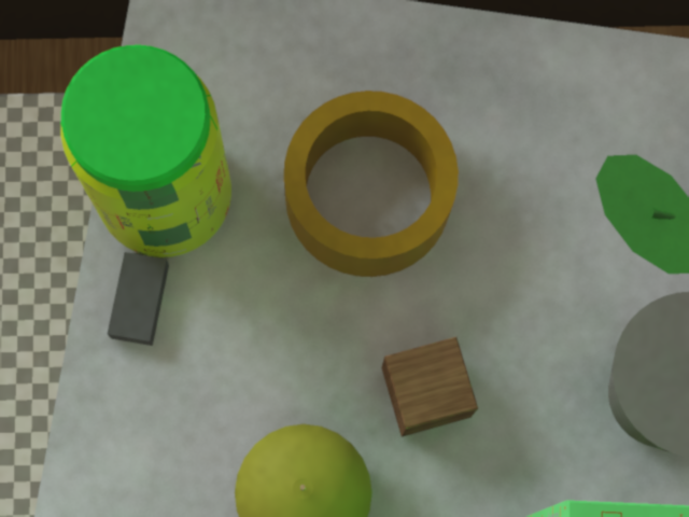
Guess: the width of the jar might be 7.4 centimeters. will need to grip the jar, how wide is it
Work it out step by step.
Distance from the camera ≈ 73.9 cm
Edges: (73, 169), (220, 133)
Span in the image = √((220 − 73)² + (169 − 133)²) = 151 px
Focal length ≈ 1430 px
Real span = distance from the camera × span in the image / focal length = 73.9 × 151 / 1430 = 7.8 cm
